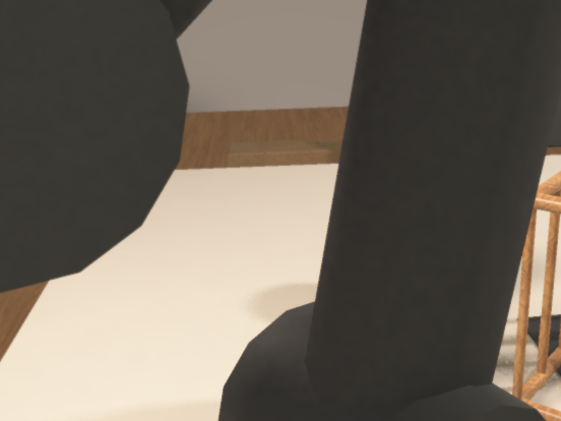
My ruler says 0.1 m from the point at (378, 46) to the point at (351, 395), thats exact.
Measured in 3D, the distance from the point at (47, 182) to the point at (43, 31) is 0.03 m.
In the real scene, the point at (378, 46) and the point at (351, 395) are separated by 0.1 m, point to point.
